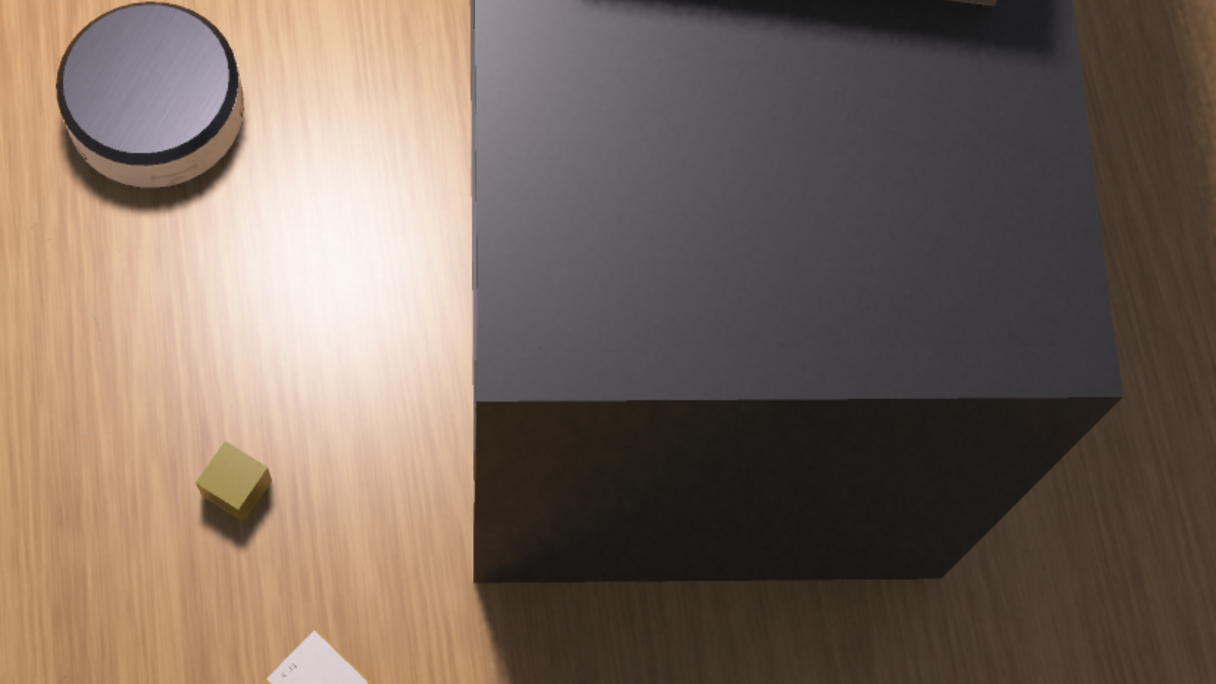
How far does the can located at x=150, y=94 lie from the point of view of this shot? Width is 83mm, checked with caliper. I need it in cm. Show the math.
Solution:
Actual size = 8.3 cm (as stated)
Edge pixels: (65, 123), (237, 66)
Size in the image = √((237 - 65)² + (123 - 66)²) = 181 px
Focal length ≈ 2030 px
Depth = focal length × actual size / size in the image = 2030 × 8.3 / 181 = 93.1 cm
